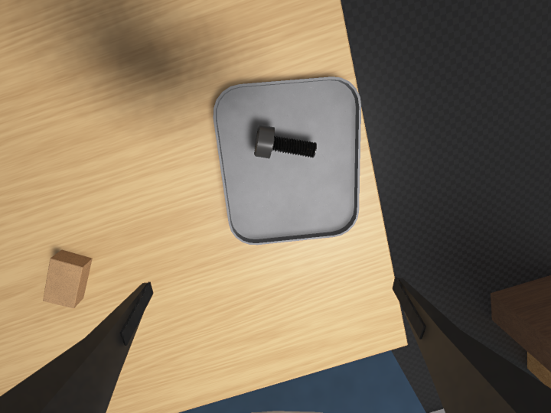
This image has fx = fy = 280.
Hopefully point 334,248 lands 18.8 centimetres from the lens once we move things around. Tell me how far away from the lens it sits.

about 42.1 centimetres

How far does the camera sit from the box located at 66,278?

about 37.9 centimetres

